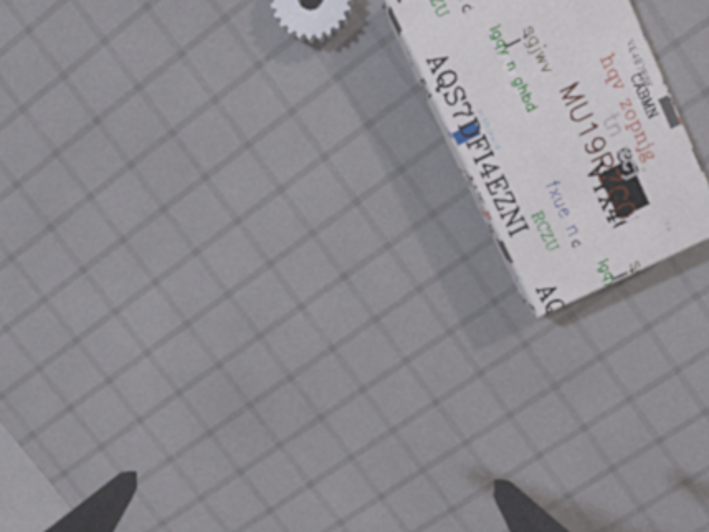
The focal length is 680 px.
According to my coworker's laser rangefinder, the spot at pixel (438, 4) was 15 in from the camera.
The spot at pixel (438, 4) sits 15 in from the camera.
